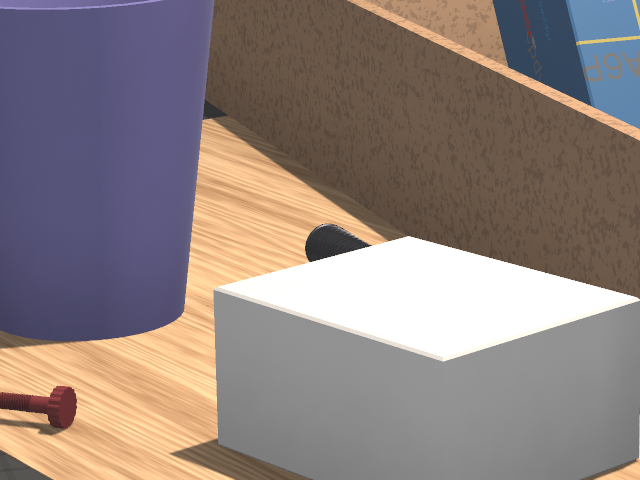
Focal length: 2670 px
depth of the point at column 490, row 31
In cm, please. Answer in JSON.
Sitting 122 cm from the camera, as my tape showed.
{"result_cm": 122}
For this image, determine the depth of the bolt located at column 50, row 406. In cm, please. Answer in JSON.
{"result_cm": 75}
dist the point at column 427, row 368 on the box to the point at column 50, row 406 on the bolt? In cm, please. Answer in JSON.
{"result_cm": 13}
